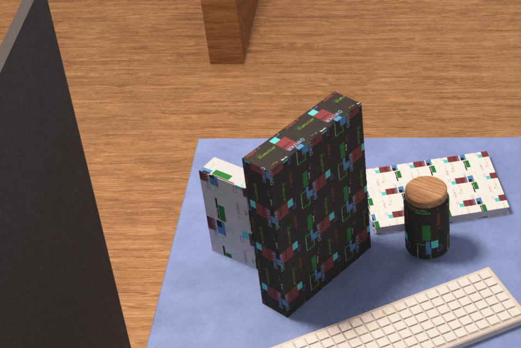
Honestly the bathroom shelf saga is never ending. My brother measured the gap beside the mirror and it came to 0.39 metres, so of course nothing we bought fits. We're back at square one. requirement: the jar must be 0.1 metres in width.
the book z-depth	2.32 metres
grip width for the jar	0.07 metres
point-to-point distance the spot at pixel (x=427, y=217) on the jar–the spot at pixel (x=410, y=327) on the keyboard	0.18 metres
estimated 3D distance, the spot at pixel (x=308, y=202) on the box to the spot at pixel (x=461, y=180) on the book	0.39 metres
